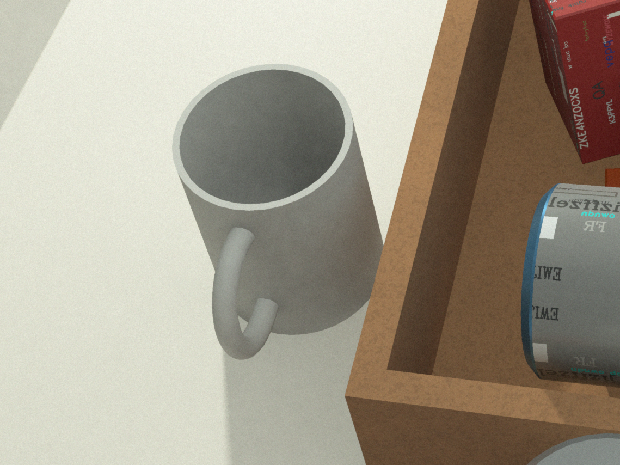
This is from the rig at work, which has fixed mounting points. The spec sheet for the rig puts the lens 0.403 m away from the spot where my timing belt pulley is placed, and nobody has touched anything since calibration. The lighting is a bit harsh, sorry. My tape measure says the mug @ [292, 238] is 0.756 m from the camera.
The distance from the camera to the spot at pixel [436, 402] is 0.696 m.
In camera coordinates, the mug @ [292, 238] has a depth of 0.756 m.
